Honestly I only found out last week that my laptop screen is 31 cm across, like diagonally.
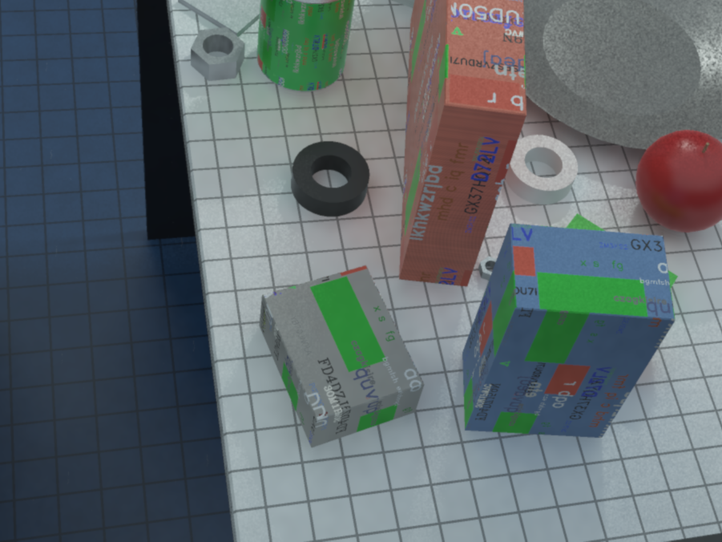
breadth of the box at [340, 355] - 9 cm
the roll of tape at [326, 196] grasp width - 6 cm
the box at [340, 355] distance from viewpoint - 85 cm
